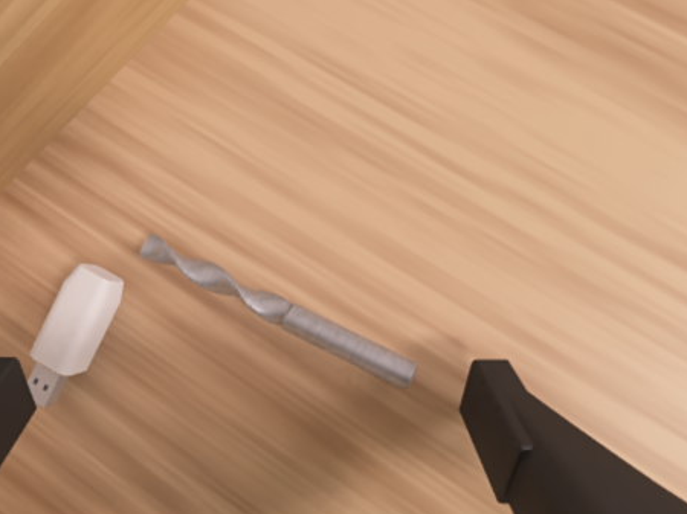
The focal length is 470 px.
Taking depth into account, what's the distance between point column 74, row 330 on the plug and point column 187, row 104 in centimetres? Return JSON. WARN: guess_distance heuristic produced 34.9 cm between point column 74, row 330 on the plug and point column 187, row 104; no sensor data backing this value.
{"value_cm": 7.2}
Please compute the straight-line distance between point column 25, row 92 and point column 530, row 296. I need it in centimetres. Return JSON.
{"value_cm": 14.2}
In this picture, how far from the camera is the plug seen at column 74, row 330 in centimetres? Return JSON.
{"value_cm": 11.8}
